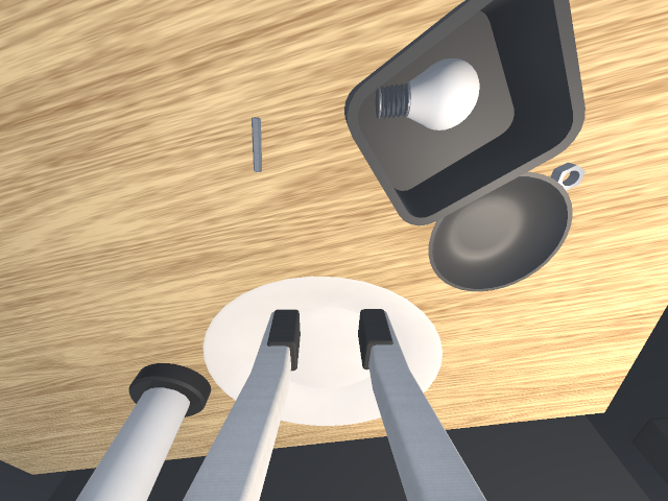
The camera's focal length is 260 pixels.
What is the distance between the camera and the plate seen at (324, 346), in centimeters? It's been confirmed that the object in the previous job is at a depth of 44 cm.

28.5 cm

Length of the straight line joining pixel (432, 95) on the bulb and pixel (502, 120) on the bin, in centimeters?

6.7 cm

